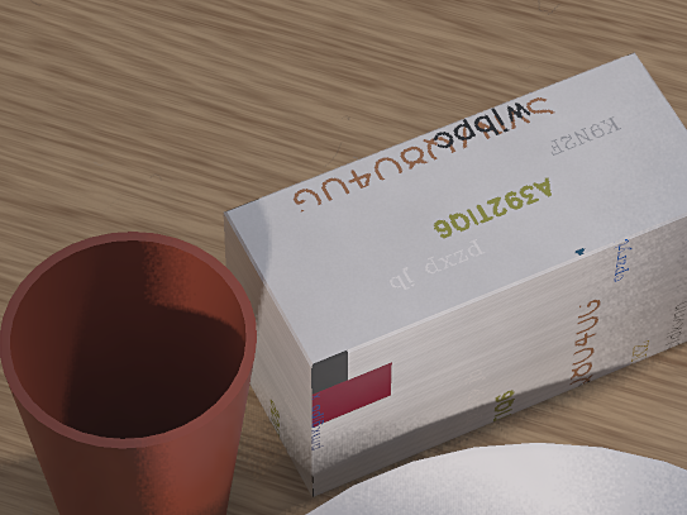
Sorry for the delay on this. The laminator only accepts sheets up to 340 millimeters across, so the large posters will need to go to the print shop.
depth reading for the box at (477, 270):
888 millimeters.
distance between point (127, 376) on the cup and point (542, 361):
124 millimeters.
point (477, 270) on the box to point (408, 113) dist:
135 millimeters.
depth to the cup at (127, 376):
916 millimeters.
